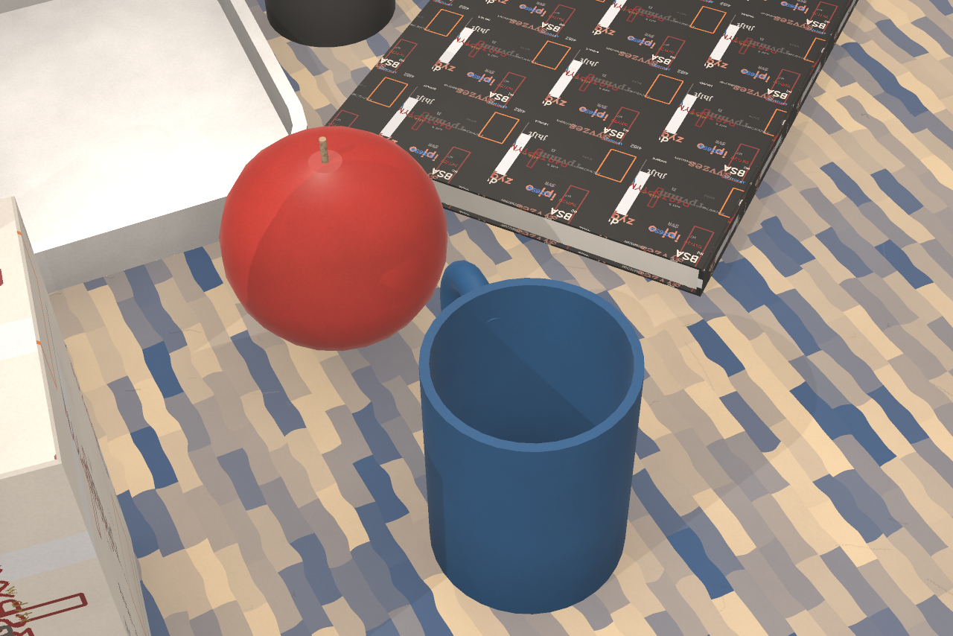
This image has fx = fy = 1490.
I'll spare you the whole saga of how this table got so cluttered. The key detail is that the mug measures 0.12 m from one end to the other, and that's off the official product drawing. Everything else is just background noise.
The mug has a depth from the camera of 0.543 m.
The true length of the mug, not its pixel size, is 0.12 m.
